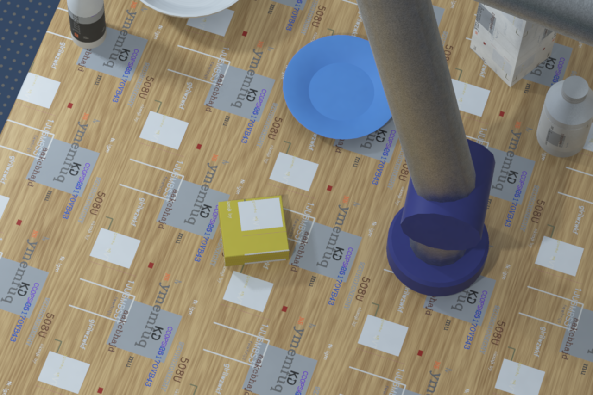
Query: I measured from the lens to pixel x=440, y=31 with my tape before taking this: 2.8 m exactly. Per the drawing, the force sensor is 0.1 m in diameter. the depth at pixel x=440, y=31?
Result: 2.8 m
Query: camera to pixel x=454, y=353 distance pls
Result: about 2.6 m
